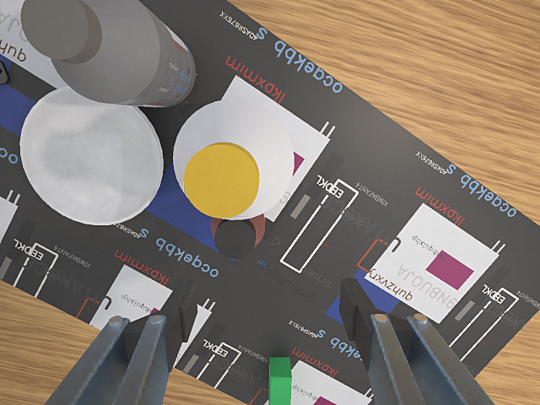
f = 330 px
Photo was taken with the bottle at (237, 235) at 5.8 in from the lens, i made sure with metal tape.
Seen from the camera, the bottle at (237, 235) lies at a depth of 5.8 in.
